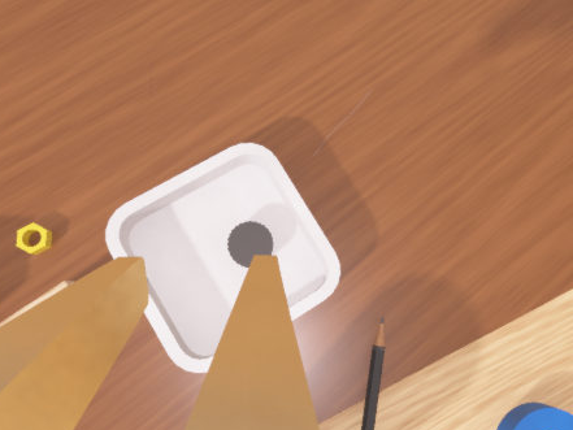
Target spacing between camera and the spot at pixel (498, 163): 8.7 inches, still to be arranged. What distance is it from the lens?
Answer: Estimated at 13.5 inches.
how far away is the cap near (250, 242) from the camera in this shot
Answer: 12.1 inches, roughly.
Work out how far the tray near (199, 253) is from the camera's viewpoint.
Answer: 12.6 inches or so.
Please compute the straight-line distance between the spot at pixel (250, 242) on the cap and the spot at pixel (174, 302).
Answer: Approximately 2.3 inches.
